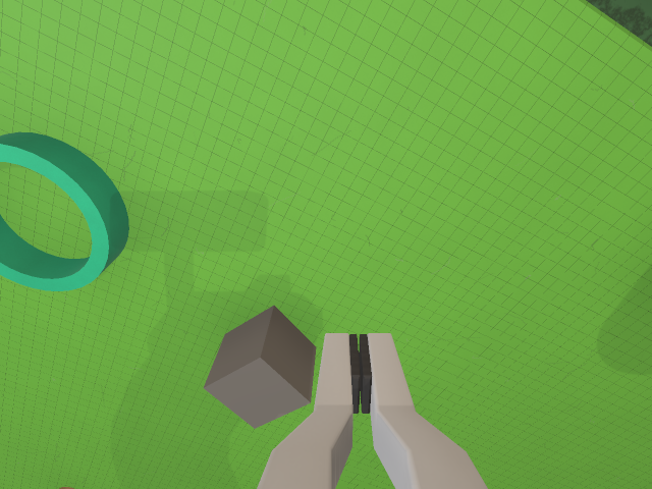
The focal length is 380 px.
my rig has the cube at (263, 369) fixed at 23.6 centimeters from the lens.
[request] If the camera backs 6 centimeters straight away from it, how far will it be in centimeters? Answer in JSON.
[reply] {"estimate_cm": 29.6}
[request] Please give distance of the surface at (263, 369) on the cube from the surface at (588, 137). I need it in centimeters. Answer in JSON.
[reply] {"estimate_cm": 23.1}
